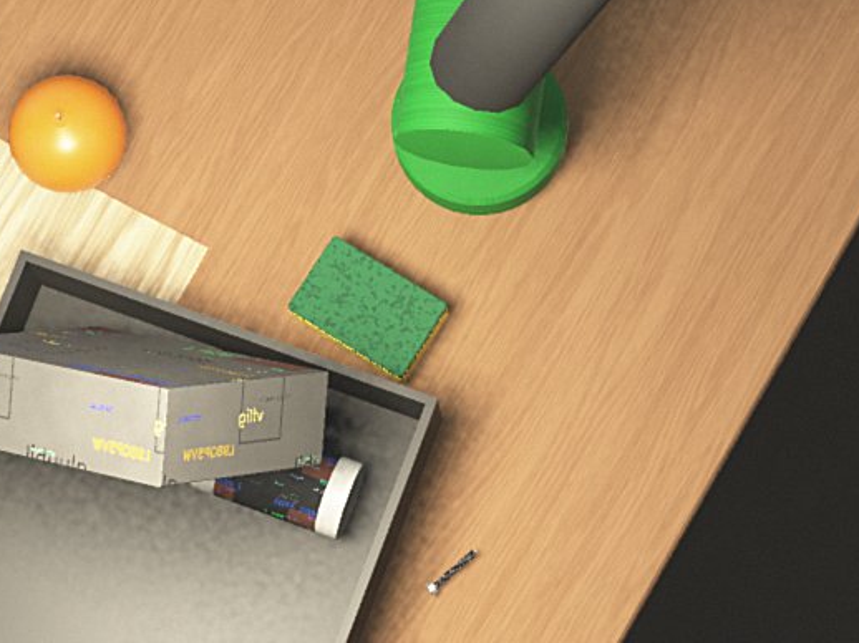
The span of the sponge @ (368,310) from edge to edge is 0.06 meters.
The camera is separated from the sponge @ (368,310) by 2.5 meters.
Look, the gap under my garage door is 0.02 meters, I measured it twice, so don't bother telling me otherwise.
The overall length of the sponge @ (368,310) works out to 0.1 meters.
